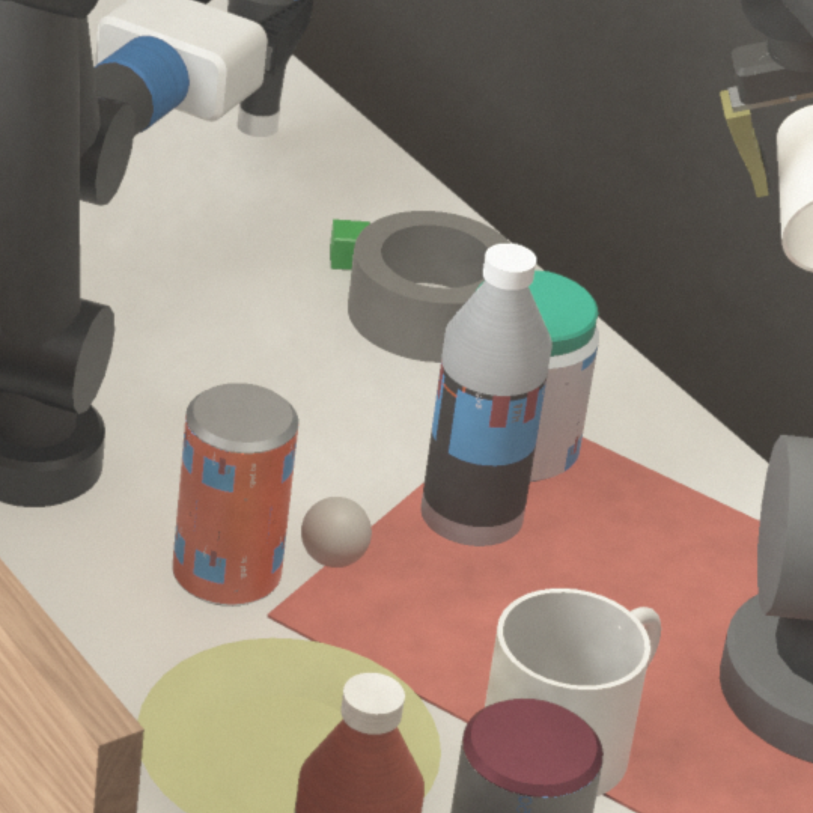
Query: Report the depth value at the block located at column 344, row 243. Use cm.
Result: 221
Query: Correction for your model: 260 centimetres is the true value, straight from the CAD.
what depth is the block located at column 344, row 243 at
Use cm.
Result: 260
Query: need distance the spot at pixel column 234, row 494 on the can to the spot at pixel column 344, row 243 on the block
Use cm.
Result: 45
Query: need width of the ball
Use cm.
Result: 5
